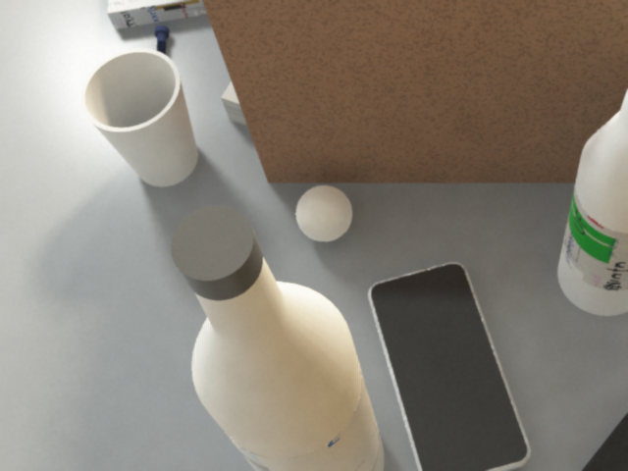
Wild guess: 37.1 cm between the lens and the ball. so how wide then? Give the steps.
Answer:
Depth ≈ 63.5 cm
Endpoints: (296, 213), (351, 213)
Size in the image = 351 − 296 = 55 px
Focal length ≈ 910 px
Actual size = depth × size in the image ÷ focal length = 63.5 × 55 ÷ 910 = 3.8 cm
